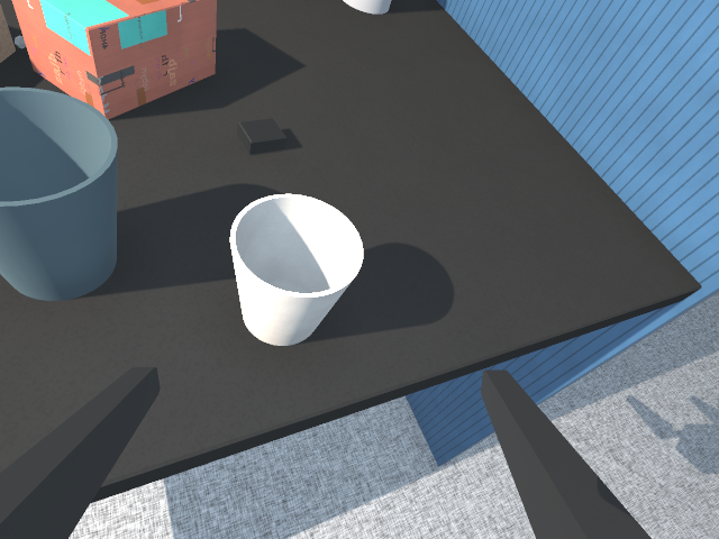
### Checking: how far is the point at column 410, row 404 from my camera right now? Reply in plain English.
The distance from the camera to the point at column 410, row 404 is 43.2 inches.

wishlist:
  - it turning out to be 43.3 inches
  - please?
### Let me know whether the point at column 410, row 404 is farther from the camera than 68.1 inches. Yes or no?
No

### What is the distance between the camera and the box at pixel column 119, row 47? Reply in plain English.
The distance between the lens and the box at pixel column 119, row 47 is 14.2 inches.

